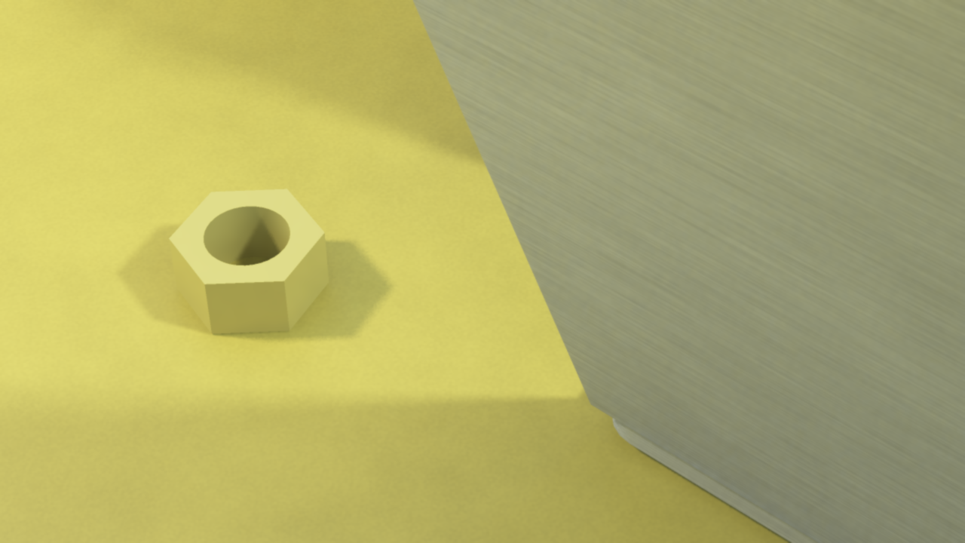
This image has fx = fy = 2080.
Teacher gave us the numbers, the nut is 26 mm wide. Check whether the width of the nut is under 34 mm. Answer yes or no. Yes
